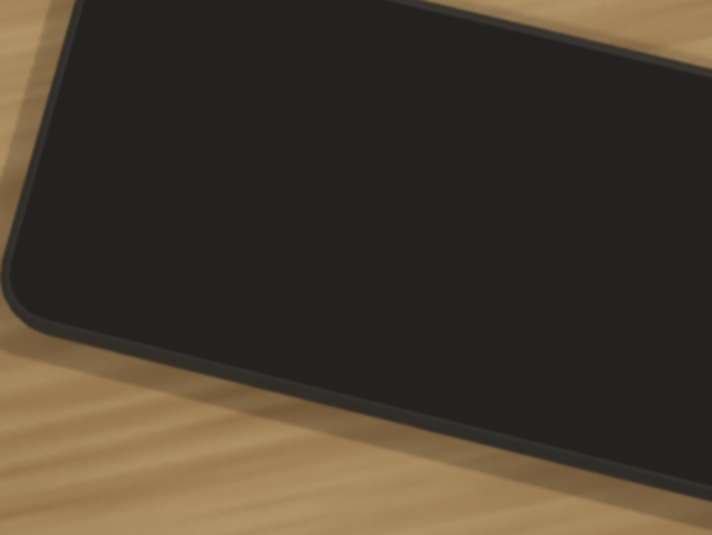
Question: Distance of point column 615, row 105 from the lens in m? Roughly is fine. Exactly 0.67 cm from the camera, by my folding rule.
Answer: I think there's been a mix-up: it looks like 0.67 m, not 0.67 cm.

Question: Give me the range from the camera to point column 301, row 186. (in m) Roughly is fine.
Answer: 0.67 m.

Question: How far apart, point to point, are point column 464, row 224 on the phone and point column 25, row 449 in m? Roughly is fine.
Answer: 0.09 m.

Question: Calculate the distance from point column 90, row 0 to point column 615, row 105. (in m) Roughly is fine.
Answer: 0.1 m.

